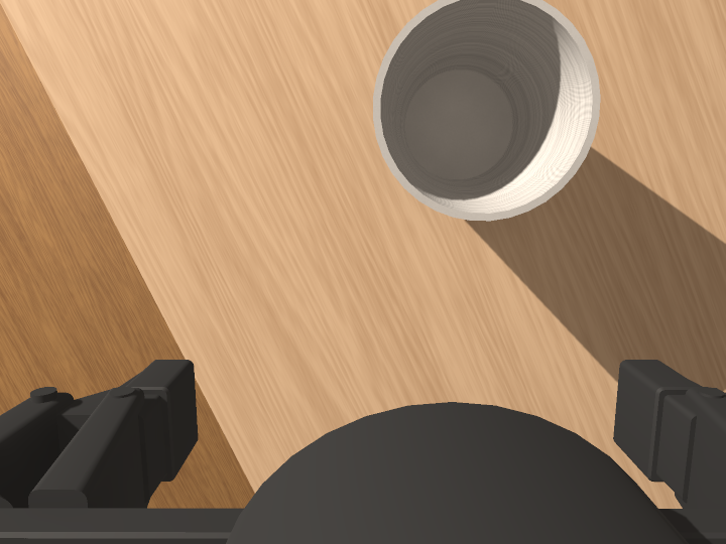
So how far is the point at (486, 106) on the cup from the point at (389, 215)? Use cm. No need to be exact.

Approximately 7 centimetres

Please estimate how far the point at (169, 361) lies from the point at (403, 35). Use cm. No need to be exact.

Approximately 15 centimetres

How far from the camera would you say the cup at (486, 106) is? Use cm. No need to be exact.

Approximately 29 centimetres

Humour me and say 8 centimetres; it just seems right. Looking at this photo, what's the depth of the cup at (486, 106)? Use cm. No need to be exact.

Approximately 29 centimetres

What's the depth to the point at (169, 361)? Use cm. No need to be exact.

Approximately 13 centimetres

